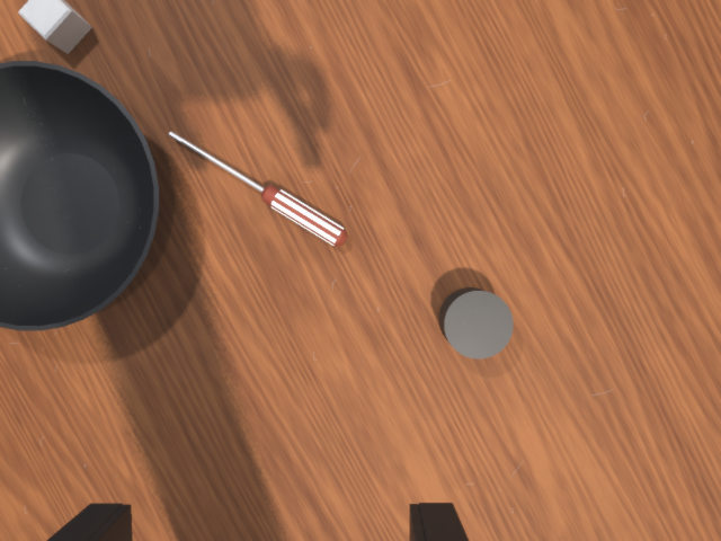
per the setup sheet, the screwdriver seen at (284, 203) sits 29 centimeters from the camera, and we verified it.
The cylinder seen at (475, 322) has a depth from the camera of 27.6 centimeters.
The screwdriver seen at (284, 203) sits 29 centimeters from the camera.
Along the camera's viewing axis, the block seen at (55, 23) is 27.9 centimeters out.
